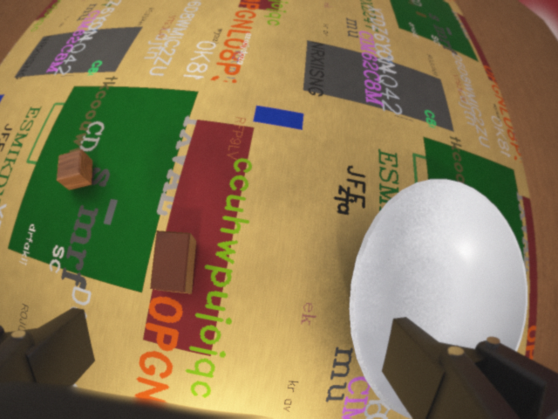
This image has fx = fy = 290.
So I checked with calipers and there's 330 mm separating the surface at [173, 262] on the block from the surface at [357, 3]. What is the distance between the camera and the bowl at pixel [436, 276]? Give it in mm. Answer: 174
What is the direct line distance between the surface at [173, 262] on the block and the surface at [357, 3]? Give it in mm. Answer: 330
